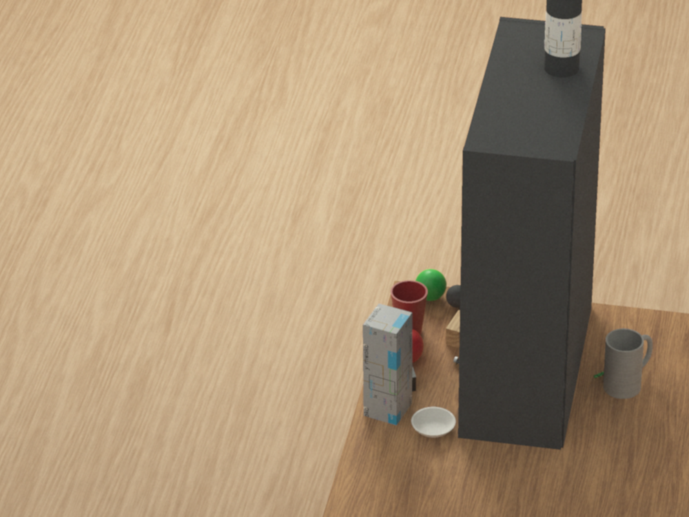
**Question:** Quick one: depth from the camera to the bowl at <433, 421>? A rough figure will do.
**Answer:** Roughly 5.1 m.

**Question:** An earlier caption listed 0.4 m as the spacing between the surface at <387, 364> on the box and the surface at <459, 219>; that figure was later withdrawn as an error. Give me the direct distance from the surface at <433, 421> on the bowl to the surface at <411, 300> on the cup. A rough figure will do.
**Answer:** Roughly 0.3 m.

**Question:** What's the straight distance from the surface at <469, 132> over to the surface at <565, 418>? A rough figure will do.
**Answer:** Roughly 0.6 m.

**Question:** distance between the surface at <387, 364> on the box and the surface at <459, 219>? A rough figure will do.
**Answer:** Roughly 1.7 m.

